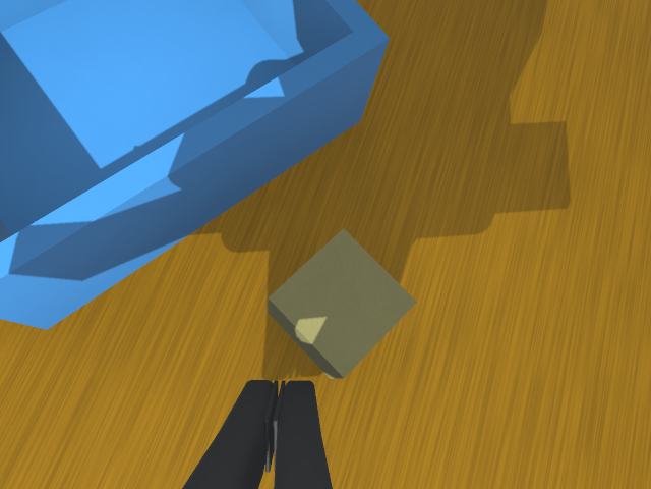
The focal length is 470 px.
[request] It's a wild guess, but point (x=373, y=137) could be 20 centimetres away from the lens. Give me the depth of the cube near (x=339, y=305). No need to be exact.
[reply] Approx. 11 centimetres.
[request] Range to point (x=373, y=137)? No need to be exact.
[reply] Approx. 15 centimetres.
